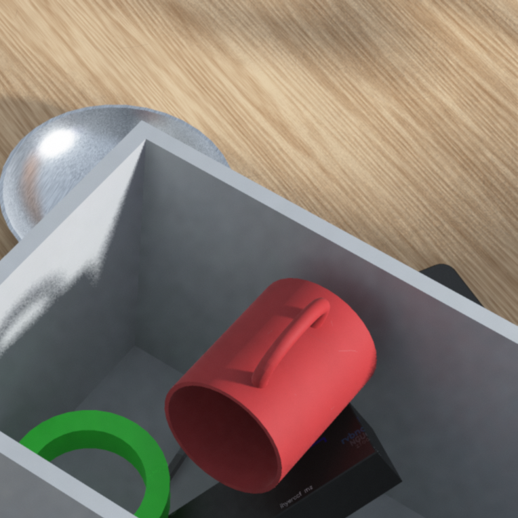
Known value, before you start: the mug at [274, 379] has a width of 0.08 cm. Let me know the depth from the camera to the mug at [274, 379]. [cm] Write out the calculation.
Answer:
0.08 cm can't be right, so I'll go by the picture.
Physical size ~ 8.5 cm
Edges: (219, 338), (324, 430)
Apparent size = sqrt((324 - 219)**2 + (430 - 338)**2) = 140 px
Focal length ~ 2250 px
Depth = focal length * physical size / apparent size = 2250 * 8.5 / 140 = 136.6 cm
